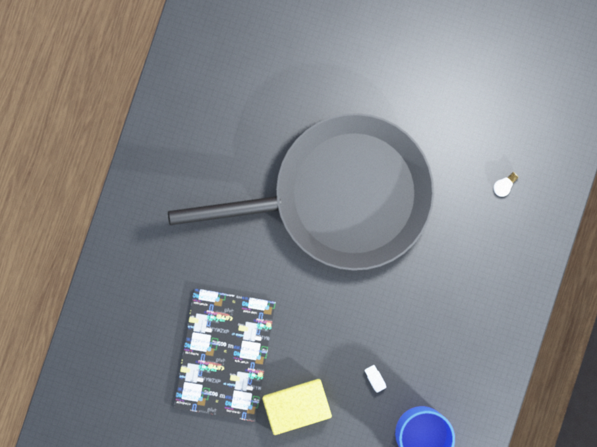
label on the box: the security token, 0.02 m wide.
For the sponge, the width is 0.06 m.
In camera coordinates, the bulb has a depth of 2.45 m.
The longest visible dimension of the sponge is 0.09 m.
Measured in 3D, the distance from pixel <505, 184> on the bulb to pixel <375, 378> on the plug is 0.36 m.
